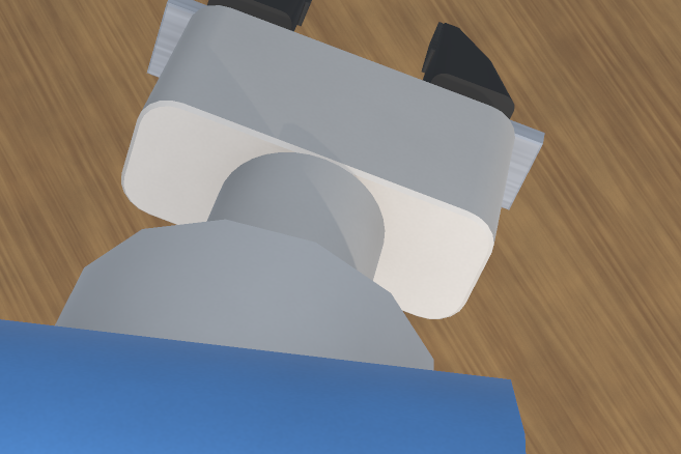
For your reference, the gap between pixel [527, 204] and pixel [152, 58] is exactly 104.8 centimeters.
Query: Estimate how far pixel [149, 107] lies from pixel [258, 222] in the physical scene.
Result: Around 4.6 centimeters.
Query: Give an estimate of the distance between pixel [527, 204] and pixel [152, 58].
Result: 104.8 centimeters.
